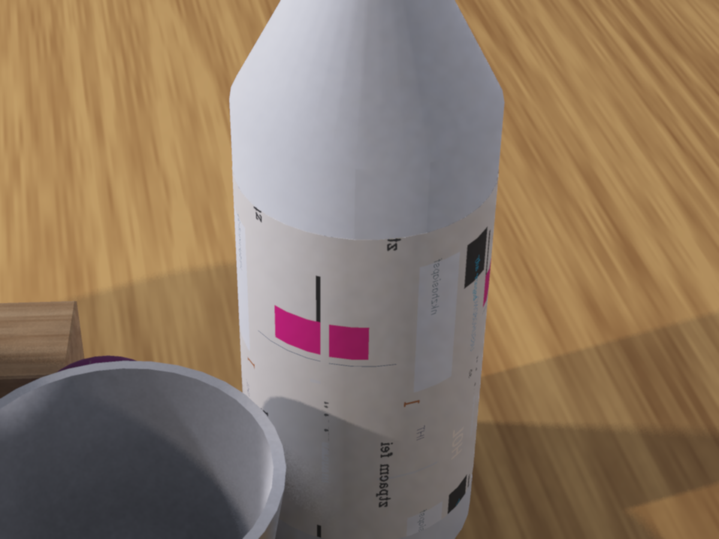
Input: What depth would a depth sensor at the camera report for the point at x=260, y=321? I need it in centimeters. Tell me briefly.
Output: The depth of the point at x=260, y=321 is 38.2 centimetres.
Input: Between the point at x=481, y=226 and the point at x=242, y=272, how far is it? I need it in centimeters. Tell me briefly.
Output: A string stretched from the point at x=242, y=272 to the point at x=481, y=226 would measure 6.6 centimetres.
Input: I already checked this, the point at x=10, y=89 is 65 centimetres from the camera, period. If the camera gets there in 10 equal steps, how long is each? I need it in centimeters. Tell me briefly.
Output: That would be 6.5 centimetres.
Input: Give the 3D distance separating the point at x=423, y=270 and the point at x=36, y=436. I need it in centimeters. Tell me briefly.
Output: From the point at x=423, y=270 to the point at x=36, y=436 it is 10.8 centimetres.
